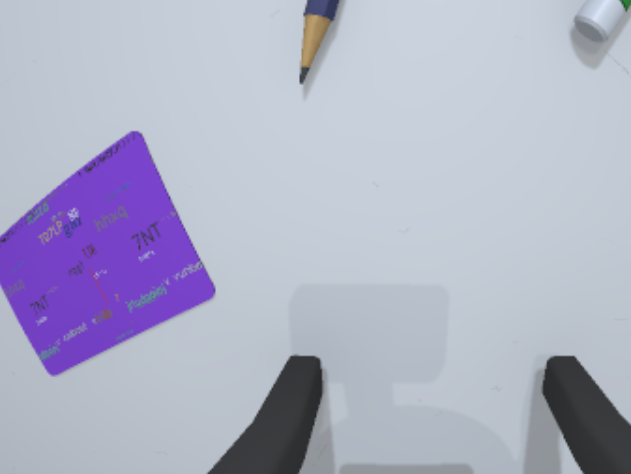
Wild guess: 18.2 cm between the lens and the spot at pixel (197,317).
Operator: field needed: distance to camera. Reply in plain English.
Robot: I'd say 13.2 cm.
